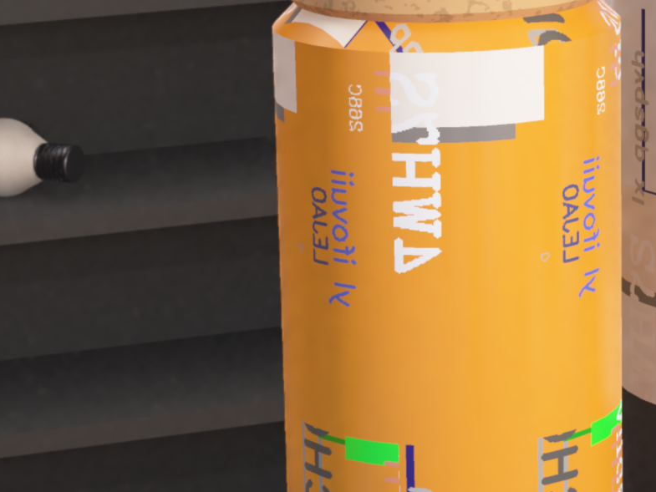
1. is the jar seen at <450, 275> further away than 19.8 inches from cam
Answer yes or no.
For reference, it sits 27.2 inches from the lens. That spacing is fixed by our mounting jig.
yes
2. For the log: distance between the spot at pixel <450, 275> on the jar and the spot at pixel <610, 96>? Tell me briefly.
Straight line: 2.3 inches.
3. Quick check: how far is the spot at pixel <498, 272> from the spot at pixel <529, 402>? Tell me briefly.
1.3 inches
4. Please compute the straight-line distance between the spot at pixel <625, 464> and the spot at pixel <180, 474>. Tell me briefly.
72.6 inches
